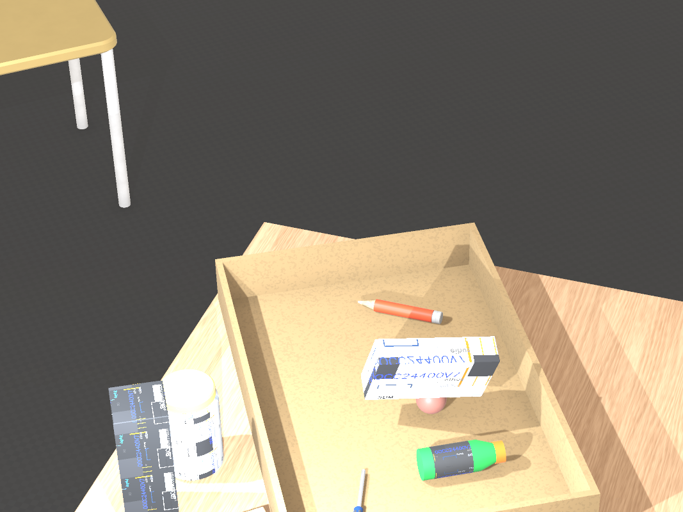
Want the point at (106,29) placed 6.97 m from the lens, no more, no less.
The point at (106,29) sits 3.98 m from the camera.
